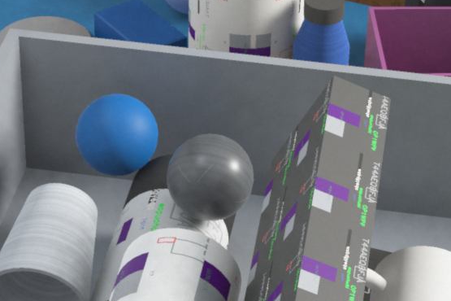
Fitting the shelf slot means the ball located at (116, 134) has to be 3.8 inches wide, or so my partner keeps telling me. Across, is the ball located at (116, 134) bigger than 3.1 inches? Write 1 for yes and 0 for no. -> 0
